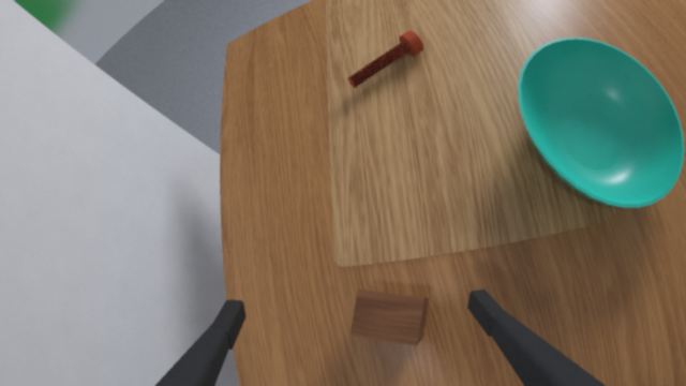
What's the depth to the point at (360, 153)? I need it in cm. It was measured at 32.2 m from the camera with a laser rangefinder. It looks closer to 32.2 cm, so I'd double-check that 32.2 m.
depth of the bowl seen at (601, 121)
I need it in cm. 23.3 cm.
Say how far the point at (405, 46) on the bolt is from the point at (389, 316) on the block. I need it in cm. 29.1 cm.
